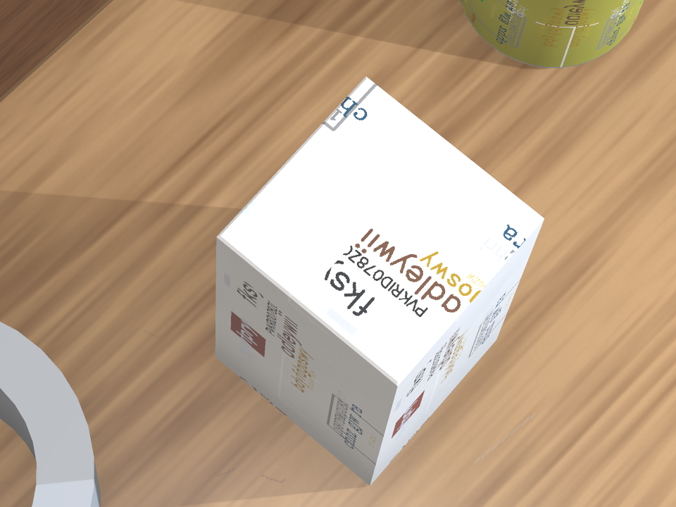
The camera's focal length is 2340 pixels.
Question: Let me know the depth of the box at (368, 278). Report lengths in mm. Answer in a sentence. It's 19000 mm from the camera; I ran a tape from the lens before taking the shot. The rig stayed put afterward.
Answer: About 663 mm, going by the photo. Is 19000 mm a typo?

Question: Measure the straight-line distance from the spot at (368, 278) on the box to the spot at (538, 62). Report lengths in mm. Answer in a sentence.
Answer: That's roughly 176 mm.

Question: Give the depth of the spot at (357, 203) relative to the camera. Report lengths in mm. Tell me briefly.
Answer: 671 mm or so.

